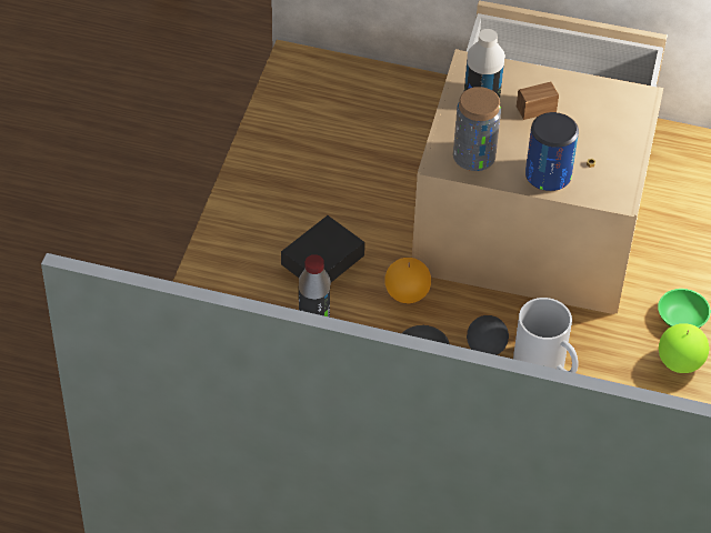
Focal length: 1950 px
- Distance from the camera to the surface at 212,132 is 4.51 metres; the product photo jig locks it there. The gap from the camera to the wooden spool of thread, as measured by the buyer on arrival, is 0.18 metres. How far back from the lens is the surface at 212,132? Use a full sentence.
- In camera coordinates, the surface at 212,132 has a depth of 4.51 metres.
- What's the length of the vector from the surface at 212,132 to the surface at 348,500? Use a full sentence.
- As the crow flies, the surface at 212,132 to the surface at 348,500 is 1.91 metres.
